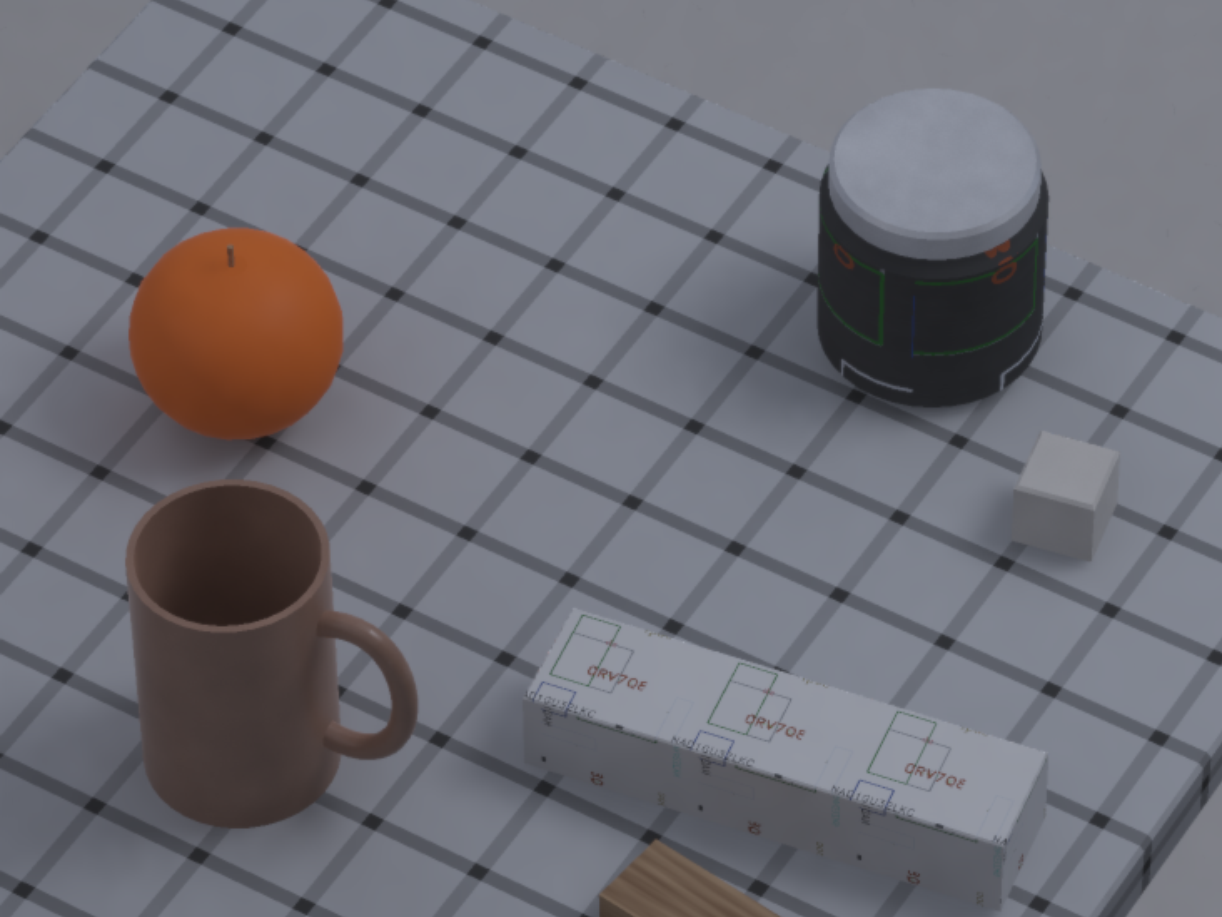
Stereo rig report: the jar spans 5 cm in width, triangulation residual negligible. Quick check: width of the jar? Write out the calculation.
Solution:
Physical size = 5.0 cm (given)
There's nothing to calculate: the width is 5.0 cm.
